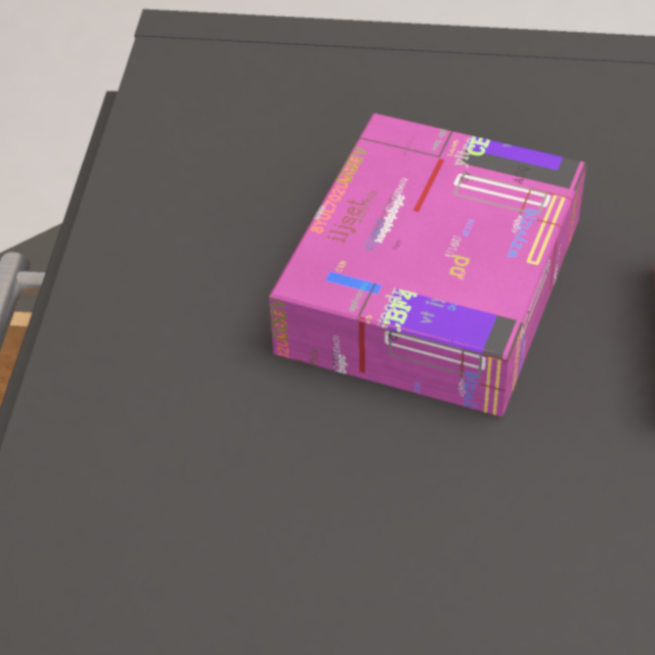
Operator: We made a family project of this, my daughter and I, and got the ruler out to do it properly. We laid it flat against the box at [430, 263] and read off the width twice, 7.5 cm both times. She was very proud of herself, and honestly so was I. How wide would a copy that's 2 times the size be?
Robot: 15 cm
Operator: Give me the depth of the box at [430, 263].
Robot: roughly 41.9 cm
